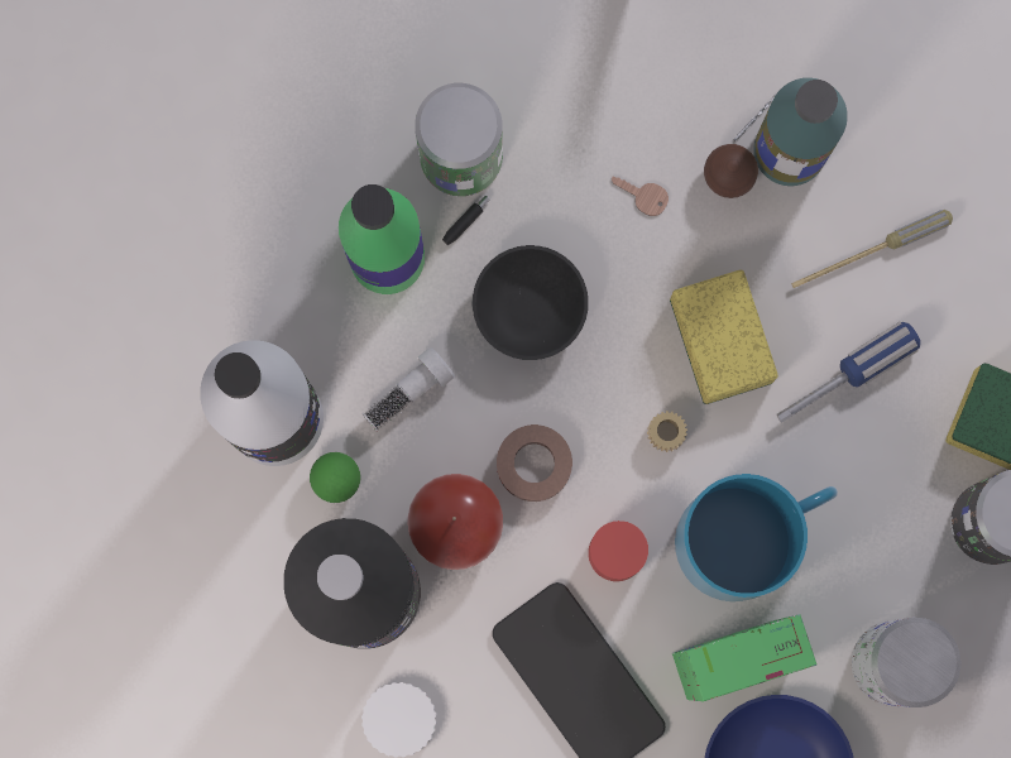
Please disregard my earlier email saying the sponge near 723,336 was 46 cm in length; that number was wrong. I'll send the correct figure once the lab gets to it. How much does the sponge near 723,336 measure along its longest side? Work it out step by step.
Distance ≈ 205.4 cm
Opposite edges: (705, 281), (741, 391)
Span in pixels = √((741 - 705)² + (391 - 281)²) = 116 px
Focal length ≈ 2650 px
Actual span = distance × span in pixels / focal length = 205.4 × 116 / 2650 = 9.0 cm
